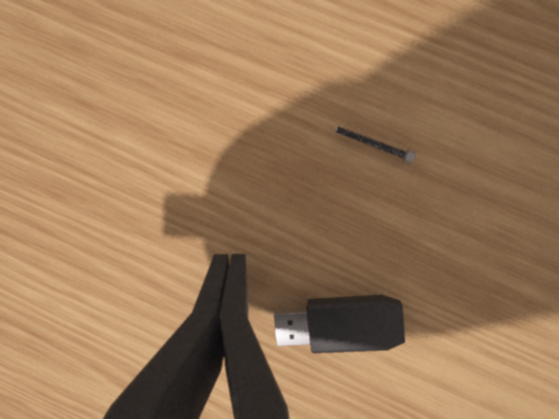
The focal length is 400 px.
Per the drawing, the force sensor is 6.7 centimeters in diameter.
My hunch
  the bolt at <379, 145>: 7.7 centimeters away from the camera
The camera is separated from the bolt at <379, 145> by 12.9 centimeters.
